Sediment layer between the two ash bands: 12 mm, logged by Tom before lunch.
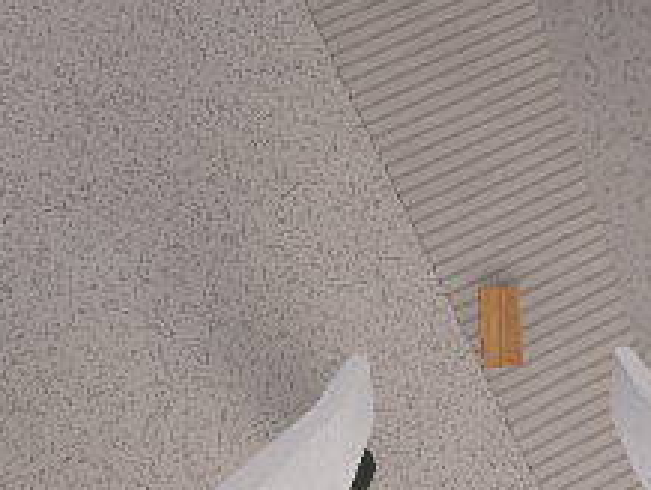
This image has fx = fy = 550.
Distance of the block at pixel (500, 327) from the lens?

351 mm

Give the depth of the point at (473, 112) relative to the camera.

387 mm

